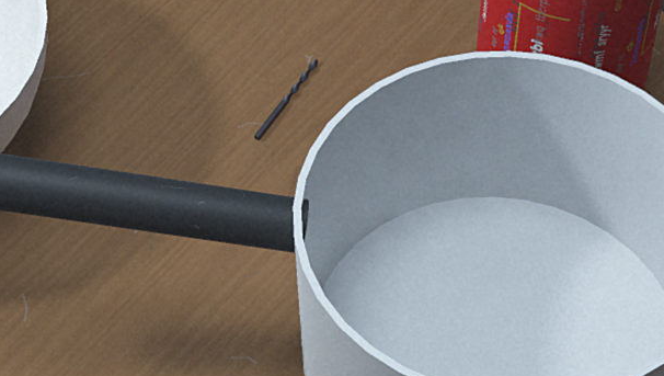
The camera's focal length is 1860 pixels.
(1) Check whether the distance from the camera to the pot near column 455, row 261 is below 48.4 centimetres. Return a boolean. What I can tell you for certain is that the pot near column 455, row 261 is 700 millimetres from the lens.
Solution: False
